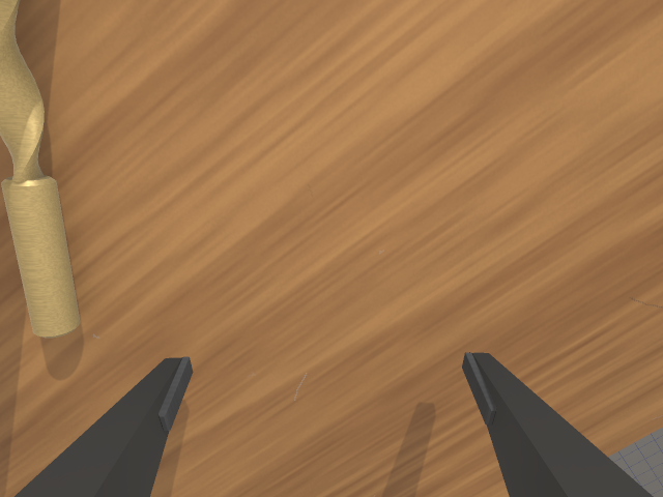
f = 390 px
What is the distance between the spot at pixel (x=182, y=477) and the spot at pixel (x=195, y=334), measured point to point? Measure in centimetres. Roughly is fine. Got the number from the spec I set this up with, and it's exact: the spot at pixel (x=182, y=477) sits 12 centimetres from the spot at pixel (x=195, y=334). The straight-line distance between the spot at pixel (x=182, y=477) and the spot at pixel (x=195, y=334) is 12 centimetres.
